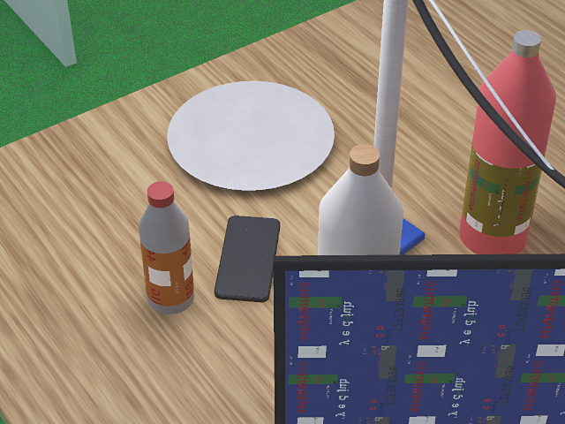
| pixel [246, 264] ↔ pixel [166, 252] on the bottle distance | 153 millimeters |
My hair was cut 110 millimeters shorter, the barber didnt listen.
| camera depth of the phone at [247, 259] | 1513 millimeters |
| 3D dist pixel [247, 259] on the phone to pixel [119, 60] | 1742 millimeters |
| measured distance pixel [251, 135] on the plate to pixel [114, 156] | 193 millimeters |
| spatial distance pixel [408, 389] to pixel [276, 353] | 121 millimeters |
